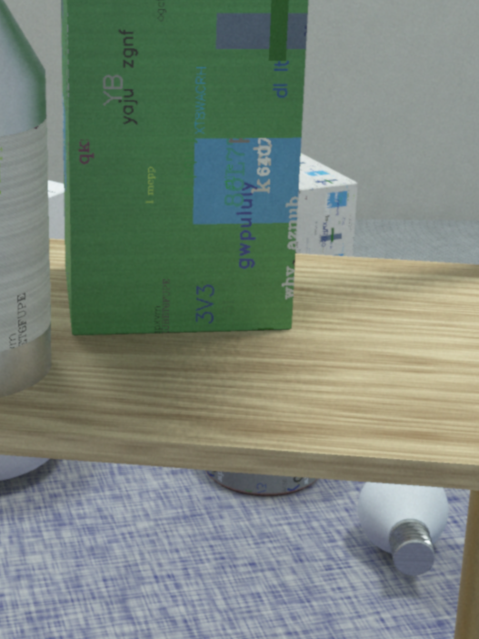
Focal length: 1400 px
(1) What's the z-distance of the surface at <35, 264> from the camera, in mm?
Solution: 418mm.
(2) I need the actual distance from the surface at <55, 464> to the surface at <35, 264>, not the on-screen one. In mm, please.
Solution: 602mm.
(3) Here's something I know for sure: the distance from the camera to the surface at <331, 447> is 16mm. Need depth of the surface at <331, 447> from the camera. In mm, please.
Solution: It looks closer to 398mm, so I'd double-check that 16mm.
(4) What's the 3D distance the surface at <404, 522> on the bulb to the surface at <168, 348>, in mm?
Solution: 440mm.
